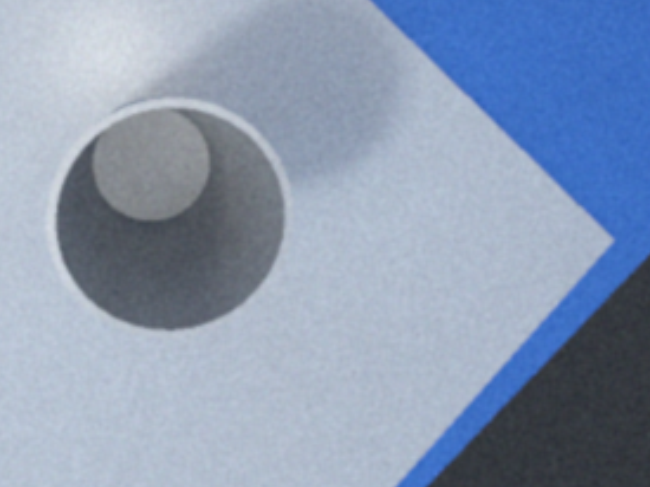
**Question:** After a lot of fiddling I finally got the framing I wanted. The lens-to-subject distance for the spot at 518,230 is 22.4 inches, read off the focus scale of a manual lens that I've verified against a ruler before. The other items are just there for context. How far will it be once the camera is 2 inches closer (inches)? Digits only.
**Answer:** 20.4

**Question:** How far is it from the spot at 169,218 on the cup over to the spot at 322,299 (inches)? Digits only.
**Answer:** 4.1

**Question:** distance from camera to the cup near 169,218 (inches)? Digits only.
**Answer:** 20

